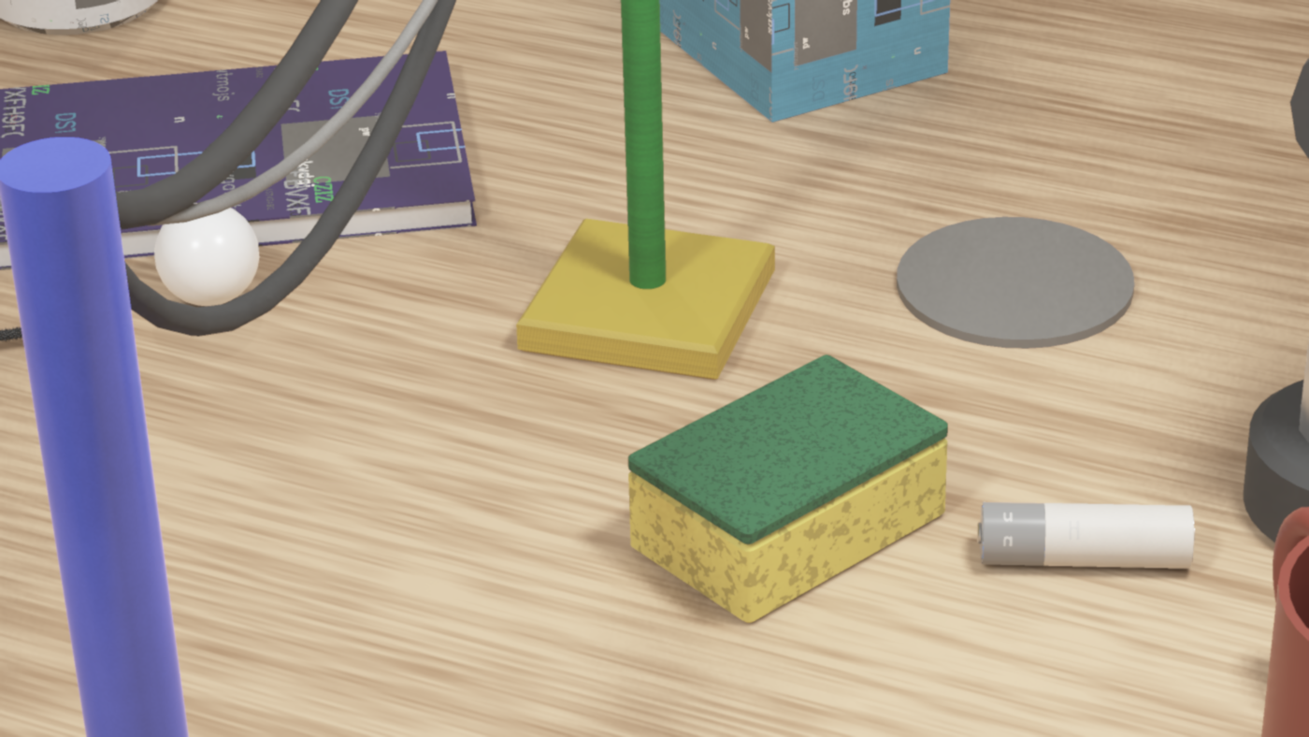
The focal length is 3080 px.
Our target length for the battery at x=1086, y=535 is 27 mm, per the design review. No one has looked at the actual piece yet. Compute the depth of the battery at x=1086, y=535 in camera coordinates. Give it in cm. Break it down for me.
Physical span ≈ 7.1 cm
Edges: (977, 533), (1193, 537)
Apparent span = √((1193 − 977)² + (537 − 533)²) = 216 px
Depth = focal length × physical span ÷ apparent span = 3080 × 7.1 ÷ 216 = 101.2 cm
